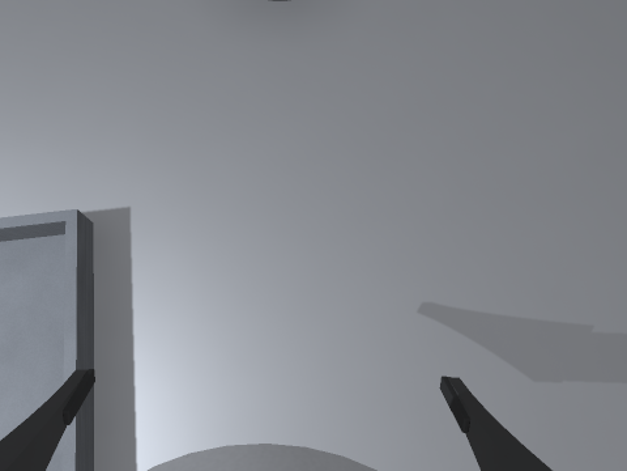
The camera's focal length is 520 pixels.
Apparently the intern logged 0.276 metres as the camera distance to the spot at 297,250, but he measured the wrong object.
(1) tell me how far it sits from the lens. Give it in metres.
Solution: 0.281 metres
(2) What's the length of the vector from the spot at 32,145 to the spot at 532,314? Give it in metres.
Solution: 0.292 metres
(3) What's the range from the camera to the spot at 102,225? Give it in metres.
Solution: 0.281 metres
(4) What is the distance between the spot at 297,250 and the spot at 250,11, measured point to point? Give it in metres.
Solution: 0.159 metres
